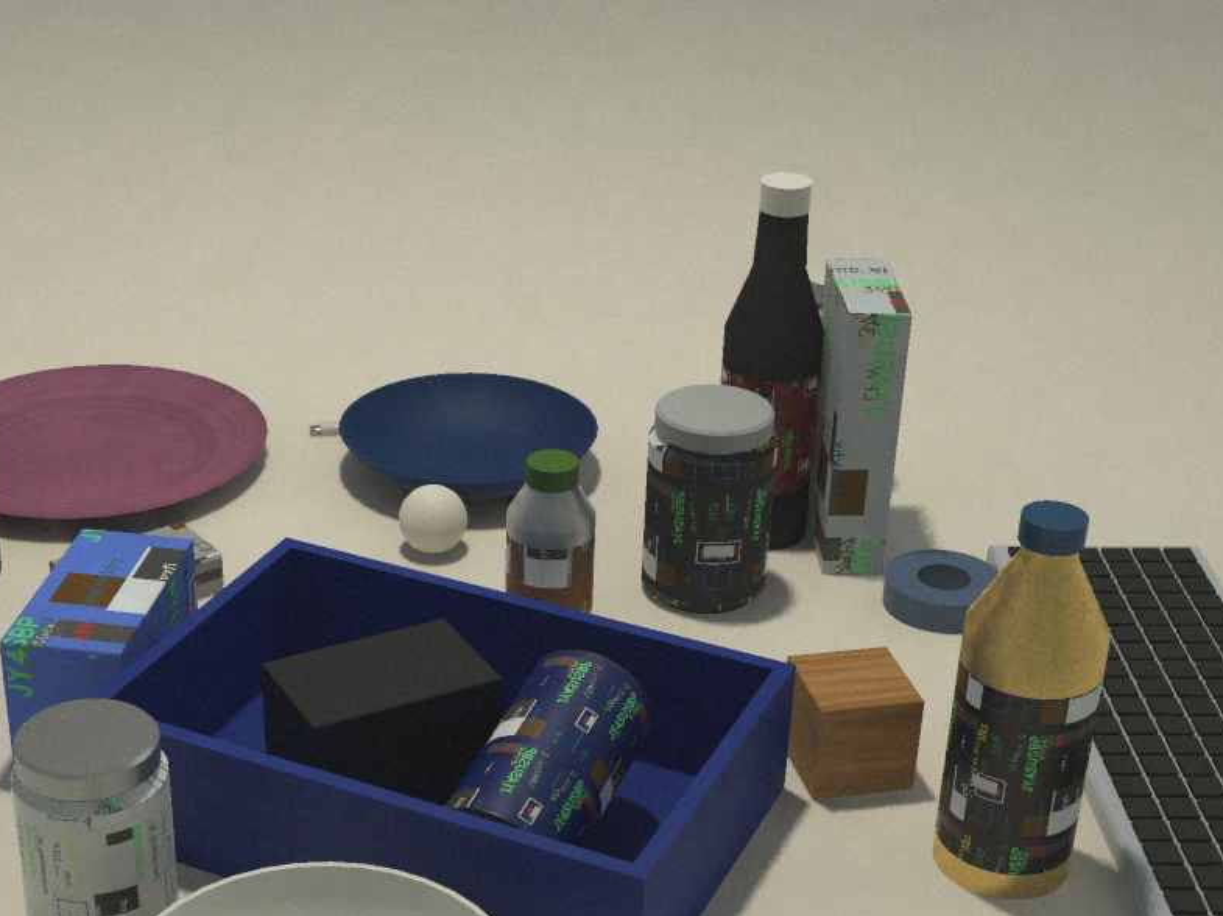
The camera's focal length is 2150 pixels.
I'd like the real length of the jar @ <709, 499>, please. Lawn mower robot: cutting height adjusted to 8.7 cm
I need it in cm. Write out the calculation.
Depth ~ 126.6 cm
Opposite edges: (703, 613), (715, 386)
Size in the image = sqrt((715 - 703)**2 + (613 - 386)**2) = 227 px
Actual size = depth * size in the image / focal length = 126.6 * 227 / 2150 = 13.4 cm
